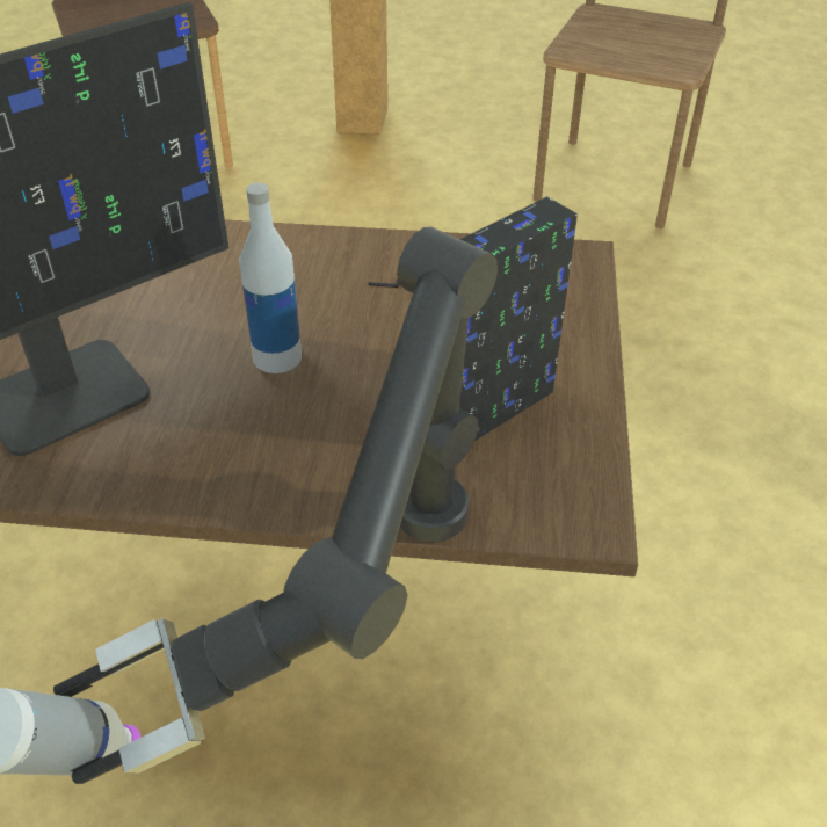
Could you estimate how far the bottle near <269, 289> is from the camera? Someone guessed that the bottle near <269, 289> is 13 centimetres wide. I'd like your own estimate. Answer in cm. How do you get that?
Actual span ≈ 7.1 cm
Edge pixels: (242, 281), (292, 274)
Span in pixels = √((292 − 242)² + (281 − 274)²) = 50 px
Focal length ≈ 990 px
Distance from the camera = focal length × actual span / span in pixels = 990 × 7.1 / 50 = 140.6 cm
